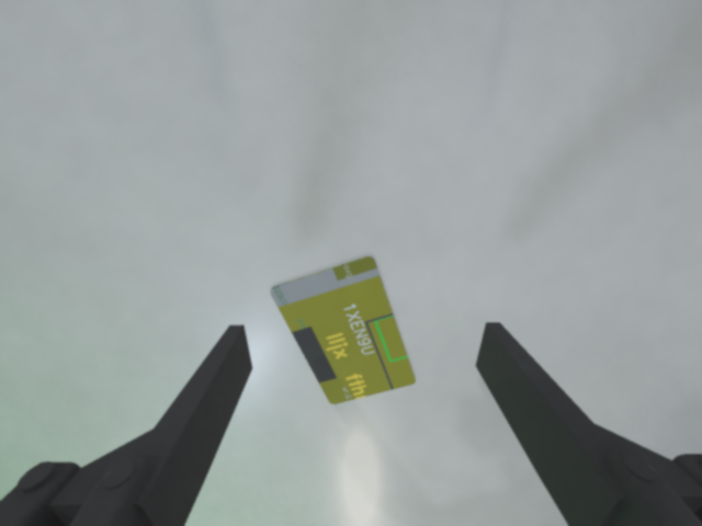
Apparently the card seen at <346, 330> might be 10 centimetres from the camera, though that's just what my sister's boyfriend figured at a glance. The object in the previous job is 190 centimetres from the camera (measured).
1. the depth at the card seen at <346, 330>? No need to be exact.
Its depth is about 14 centimetres.
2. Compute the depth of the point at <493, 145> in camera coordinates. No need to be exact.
That's 11 centimetres.
